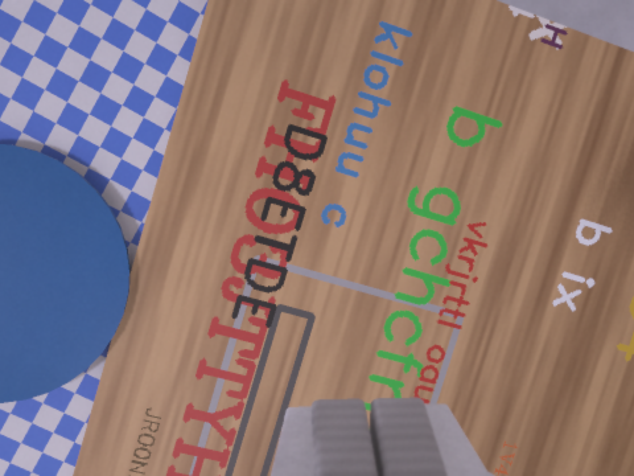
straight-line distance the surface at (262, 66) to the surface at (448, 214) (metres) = 0.091
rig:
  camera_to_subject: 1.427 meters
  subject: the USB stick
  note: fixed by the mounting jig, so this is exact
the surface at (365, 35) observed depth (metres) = 0.243
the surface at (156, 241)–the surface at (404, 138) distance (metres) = 0.101
